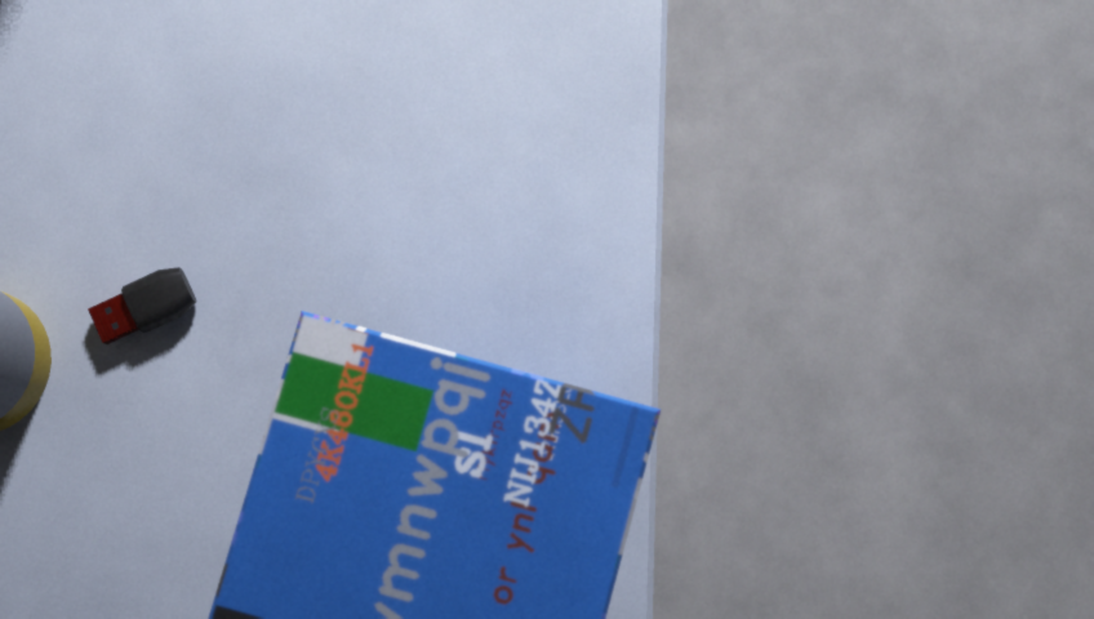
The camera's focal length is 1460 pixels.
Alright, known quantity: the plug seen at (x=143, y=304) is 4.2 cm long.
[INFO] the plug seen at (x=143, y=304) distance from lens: 59.1 cm
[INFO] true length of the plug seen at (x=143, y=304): 4.2 cm
